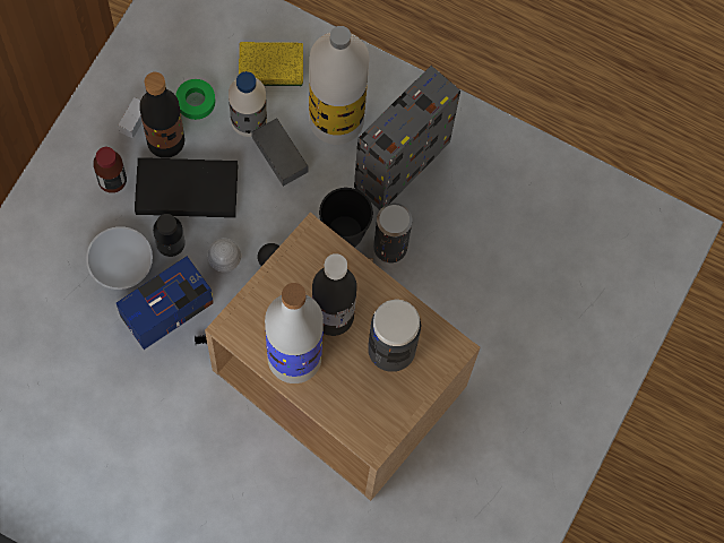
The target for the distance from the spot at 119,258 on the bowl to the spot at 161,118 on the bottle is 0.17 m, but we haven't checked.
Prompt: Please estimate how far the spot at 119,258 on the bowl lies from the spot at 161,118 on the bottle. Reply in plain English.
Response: Approximately 0.24 m.

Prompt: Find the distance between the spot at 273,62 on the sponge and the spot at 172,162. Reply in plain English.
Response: I get 0.23 m.

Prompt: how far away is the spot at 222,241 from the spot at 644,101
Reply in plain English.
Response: The distance is about 1.31 m.

